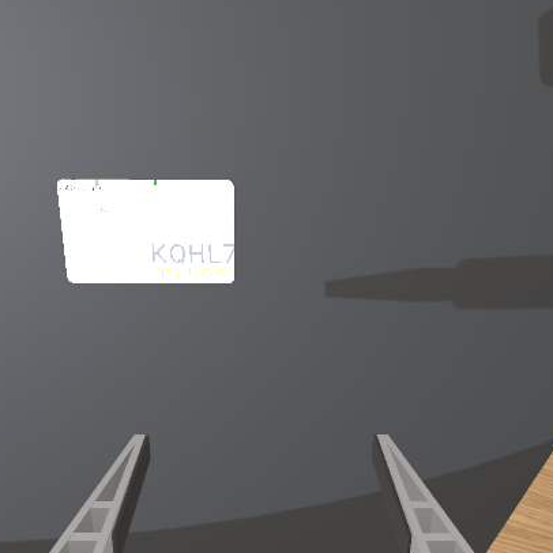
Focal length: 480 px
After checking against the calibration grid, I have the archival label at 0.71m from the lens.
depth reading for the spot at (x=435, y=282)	0.26m
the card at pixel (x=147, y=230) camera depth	0.24m
